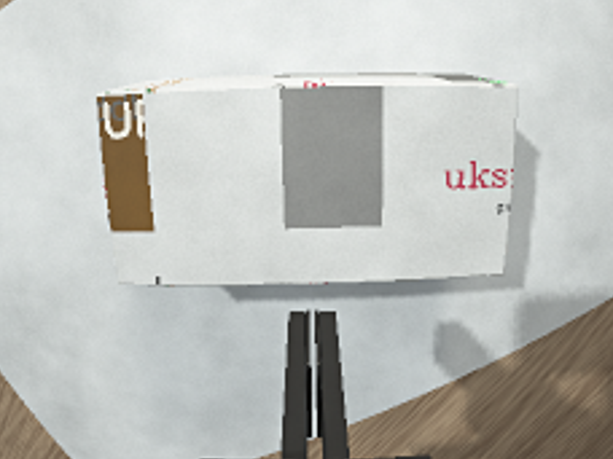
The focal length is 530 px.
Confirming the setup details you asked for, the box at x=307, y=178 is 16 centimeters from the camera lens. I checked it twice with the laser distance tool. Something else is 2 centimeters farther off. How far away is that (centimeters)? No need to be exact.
18
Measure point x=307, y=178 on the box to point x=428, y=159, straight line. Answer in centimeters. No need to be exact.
4
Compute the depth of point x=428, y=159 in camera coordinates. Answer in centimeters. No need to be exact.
16
